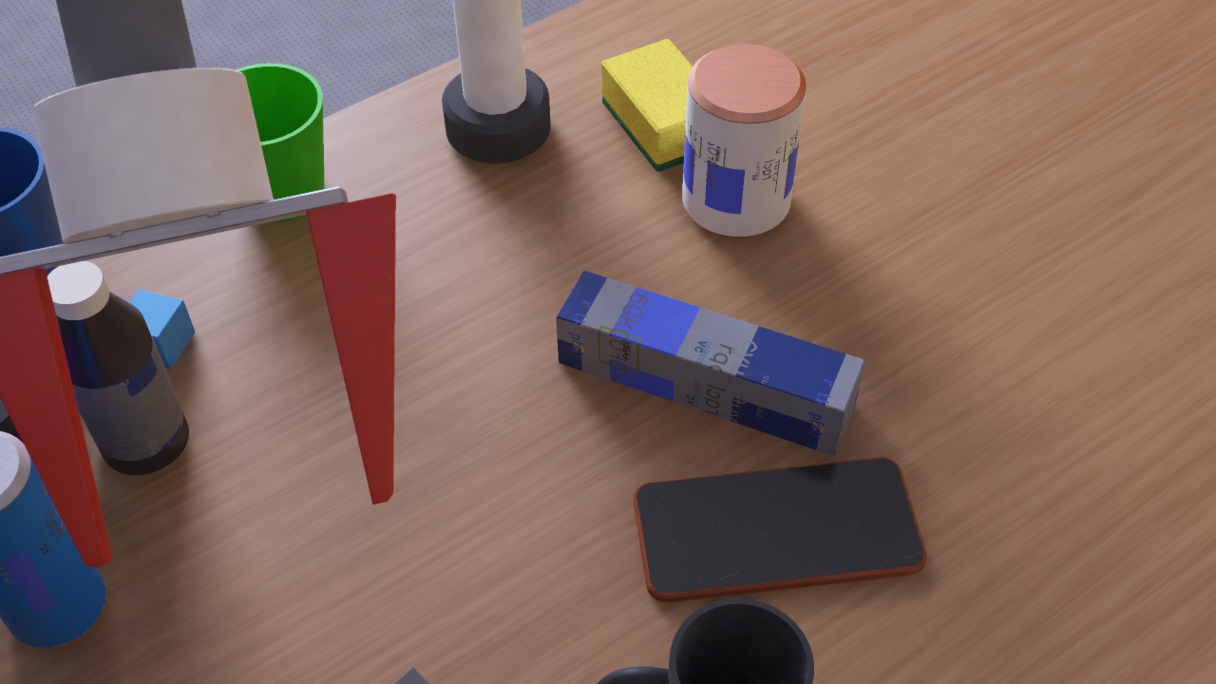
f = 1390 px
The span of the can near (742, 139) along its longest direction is 0.125 meters.
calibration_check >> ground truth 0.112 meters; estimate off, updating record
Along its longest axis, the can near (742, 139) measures 0.112 meters.
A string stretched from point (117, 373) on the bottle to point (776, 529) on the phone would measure 0.333 meters.
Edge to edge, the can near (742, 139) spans 0.064 meters.
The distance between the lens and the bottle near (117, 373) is 0.672 meters.
